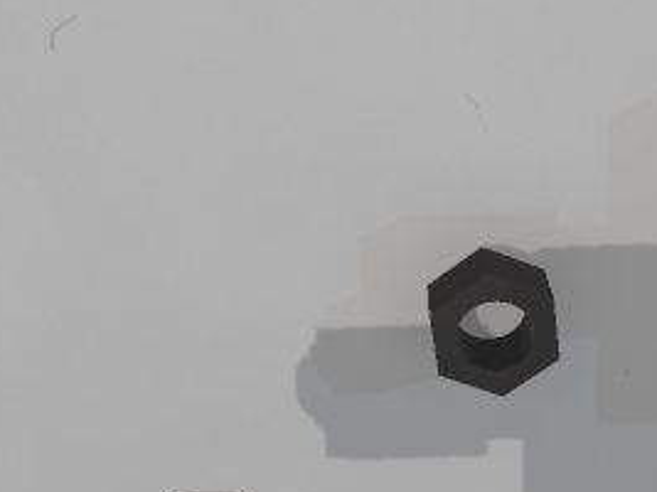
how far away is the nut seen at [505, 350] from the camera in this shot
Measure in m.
Around 0.145 meters.
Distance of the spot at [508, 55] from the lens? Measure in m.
0.131 meters or so.
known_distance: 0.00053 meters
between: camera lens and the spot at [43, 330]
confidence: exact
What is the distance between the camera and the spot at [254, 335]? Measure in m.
Close to 0.153 meters.
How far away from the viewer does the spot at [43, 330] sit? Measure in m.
It looks closer to 0.156 meters, so I'd double-check that 0.00053 meters.
